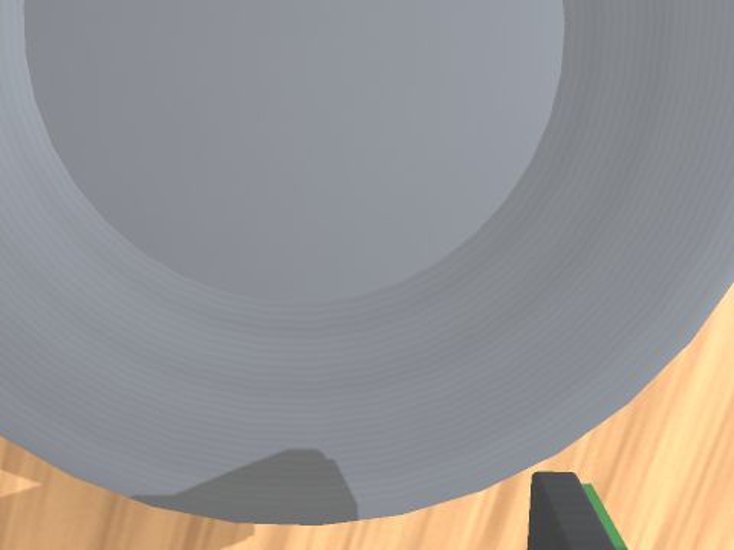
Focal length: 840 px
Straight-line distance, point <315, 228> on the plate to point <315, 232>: 0.1cm.
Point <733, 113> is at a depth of 14.7cm.
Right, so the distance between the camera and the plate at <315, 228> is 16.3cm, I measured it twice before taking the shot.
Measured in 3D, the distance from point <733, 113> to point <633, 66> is 1.9cm.
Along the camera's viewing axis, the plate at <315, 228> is 16.3cm out.
